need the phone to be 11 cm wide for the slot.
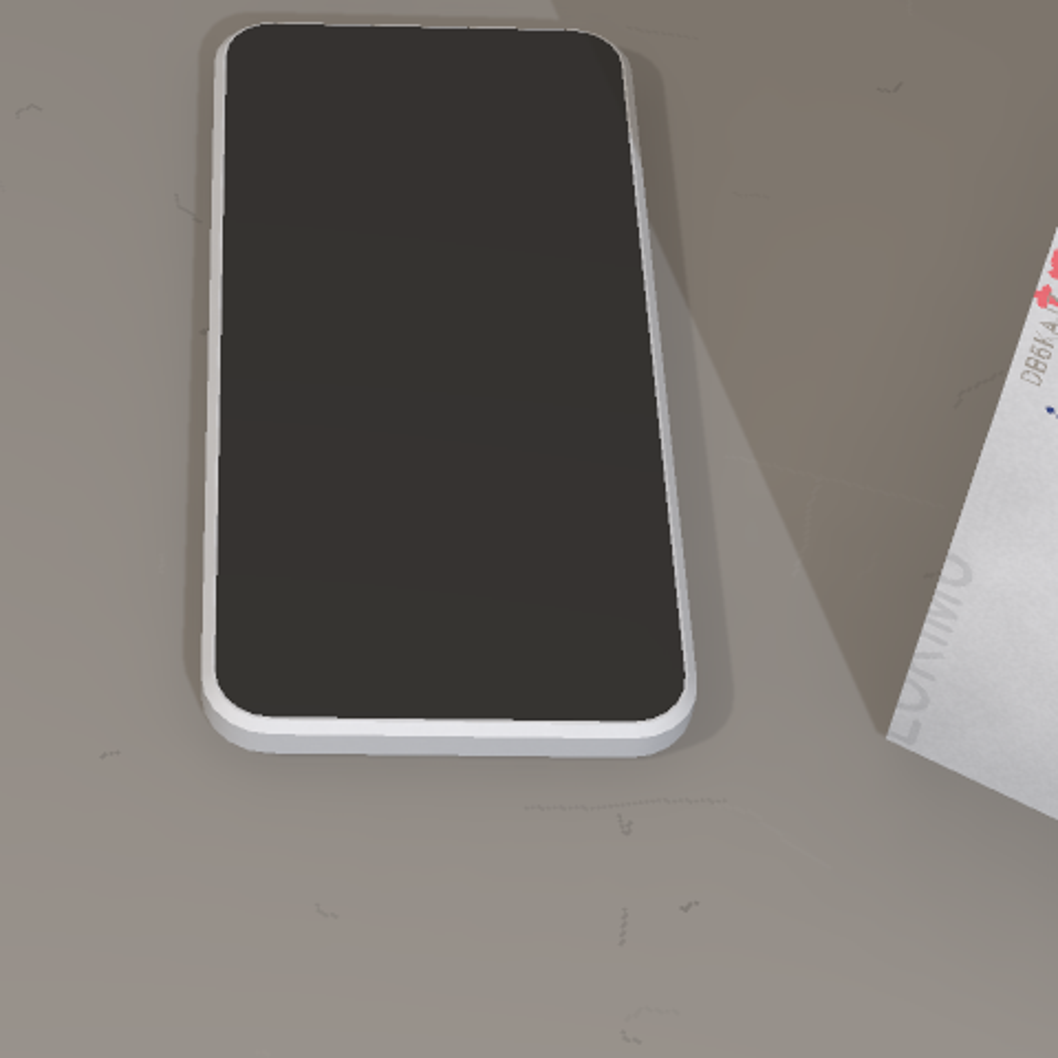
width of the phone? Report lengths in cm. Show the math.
Distance from the camera ~ 46.5 cm
Edge pixels: (208, 386), (664, 393)
Size in pixels = sqrt((664 - 208)**2 + (393 - 386)**2) = 456 px
Focal length ~ 2900 px
True size = distance from the camera * size in pixels / focal length = 46.5 * 456 / 2900 = 7.3 cm
